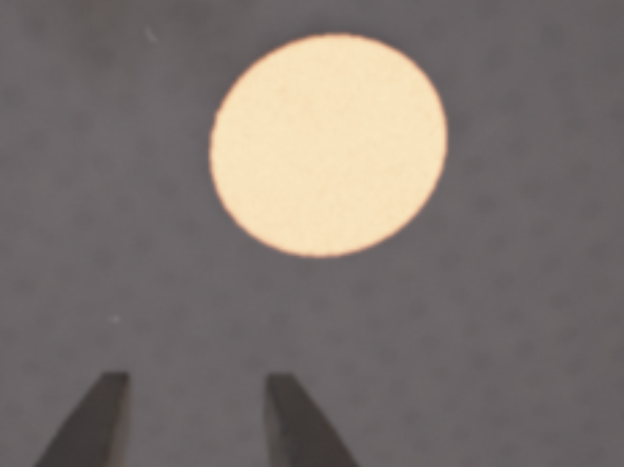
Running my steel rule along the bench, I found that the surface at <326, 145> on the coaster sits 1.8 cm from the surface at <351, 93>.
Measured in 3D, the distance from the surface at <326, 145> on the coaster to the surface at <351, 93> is 1.8 cm.
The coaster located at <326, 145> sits 17.3 cm from the camera.
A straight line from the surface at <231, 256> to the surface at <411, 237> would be 6.2 cm long.
